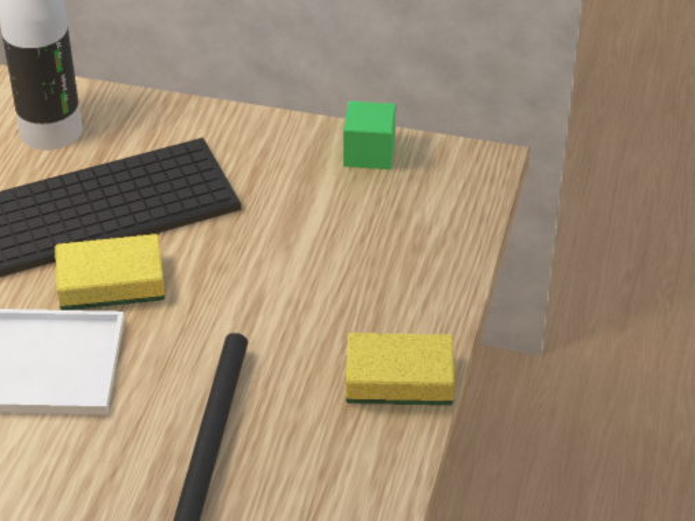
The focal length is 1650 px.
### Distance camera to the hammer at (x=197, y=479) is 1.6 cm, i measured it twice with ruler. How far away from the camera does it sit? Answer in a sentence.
I think there's been a mix-up: it looks like 1.57 m, not 1.6 cm.

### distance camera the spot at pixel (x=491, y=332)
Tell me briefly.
2.71 m.

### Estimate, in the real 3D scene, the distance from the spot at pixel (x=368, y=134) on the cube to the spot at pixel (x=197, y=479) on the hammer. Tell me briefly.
Approximately 0.52 m.

